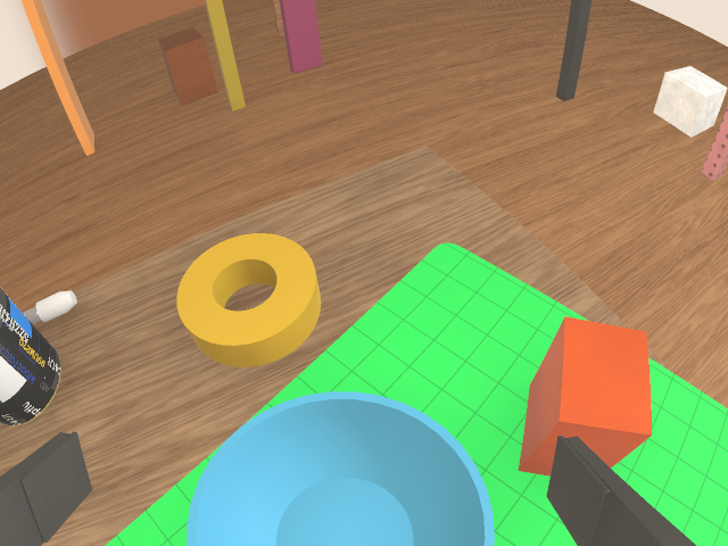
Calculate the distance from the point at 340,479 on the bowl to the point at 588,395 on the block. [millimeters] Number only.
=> 94
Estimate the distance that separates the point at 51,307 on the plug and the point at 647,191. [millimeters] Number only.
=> 1823
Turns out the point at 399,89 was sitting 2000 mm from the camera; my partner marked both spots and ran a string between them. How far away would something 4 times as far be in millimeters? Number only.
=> 8000
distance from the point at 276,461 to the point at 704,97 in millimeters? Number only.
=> 2264
